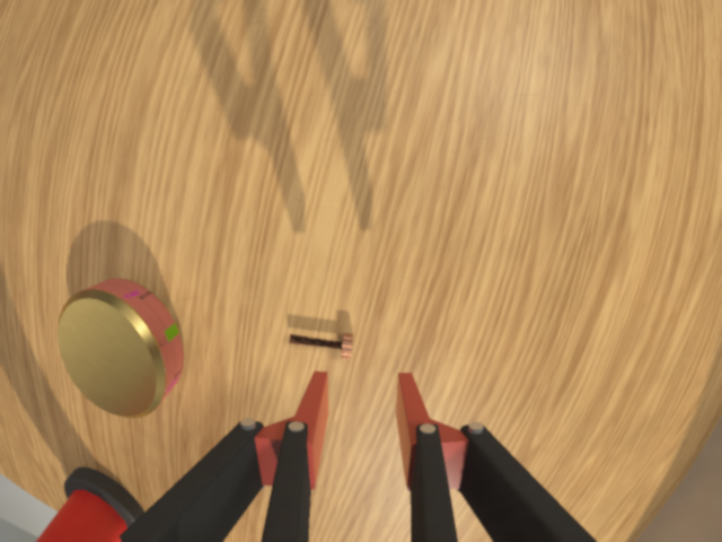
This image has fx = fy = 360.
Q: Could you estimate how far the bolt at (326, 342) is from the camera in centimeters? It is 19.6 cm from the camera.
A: 19.6 centimetres
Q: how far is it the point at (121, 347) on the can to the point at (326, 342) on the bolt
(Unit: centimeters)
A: 11.7 centimetres
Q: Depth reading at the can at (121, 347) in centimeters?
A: 16.7 centimetres
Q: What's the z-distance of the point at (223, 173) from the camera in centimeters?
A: 18.3 centimetres
